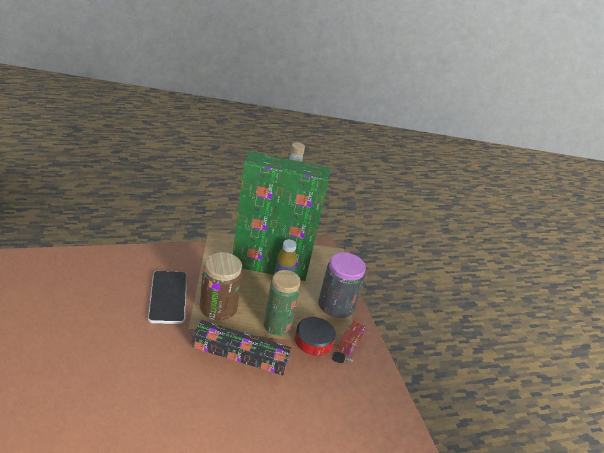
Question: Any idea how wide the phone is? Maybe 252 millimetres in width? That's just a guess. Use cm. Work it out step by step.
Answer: Depth ≈ 123.8 cm
Edges: (150, 296), (186, 298)
Size in pixels = √((186 − 150)² + (298 − 296)²) = 36 px
Focal length ≈ 560 px
True size = depth × size in pixels / focal length = 123.8 × 36 / 560 = 8.0 cm
